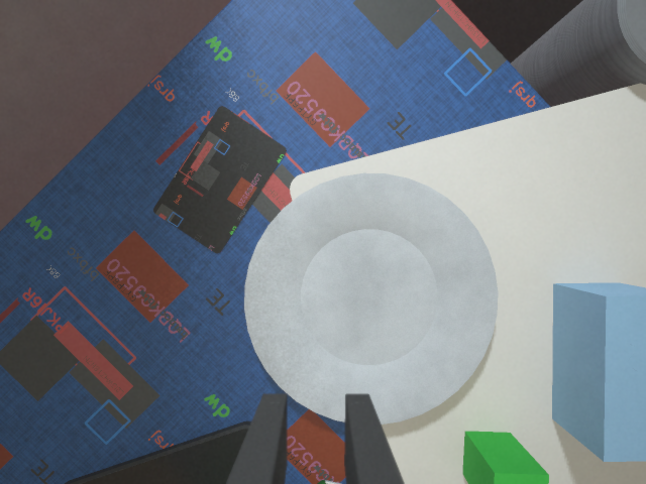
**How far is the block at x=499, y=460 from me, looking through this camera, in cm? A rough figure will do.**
Approx. 23 centimeters

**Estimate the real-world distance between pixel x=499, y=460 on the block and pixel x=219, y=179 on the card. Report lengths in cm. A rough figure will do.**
Approx. 25 centimeters

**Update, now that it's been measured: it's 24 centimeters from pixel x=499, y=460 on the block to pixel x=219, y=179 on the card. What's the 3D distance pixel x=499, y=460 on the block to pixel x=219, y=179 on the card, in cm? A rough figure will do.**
24 centimeters

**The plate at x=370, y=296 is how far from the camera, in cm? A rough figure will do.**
Approx. 25 centimeters

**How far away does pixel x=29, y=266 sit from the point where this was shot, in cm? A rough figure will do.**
Approx. 25 centimeters

